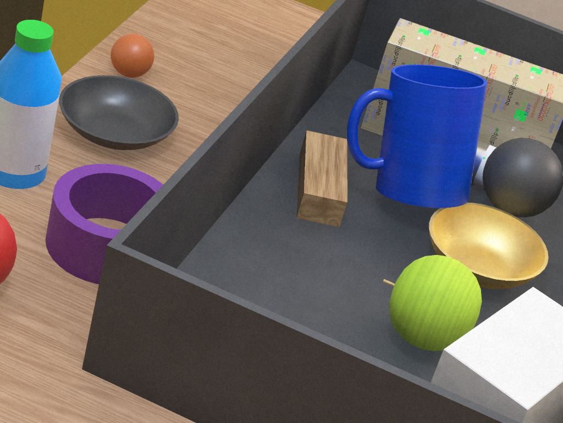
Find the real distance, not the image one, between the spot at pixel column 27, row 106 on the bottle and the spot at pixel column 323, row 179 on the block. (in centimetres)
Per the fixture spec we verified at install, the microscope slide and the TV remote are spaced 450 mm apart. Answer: About 27.7 cm.
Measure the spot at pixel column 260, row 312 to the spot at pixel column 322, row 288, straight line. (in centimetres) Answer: About 23.5 cm.
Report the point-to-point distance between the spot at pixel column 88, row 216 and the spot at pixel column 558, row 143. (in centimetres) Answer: About 53.9 cm.
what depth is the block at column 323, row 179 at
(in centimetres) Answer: About 130.4 cm.
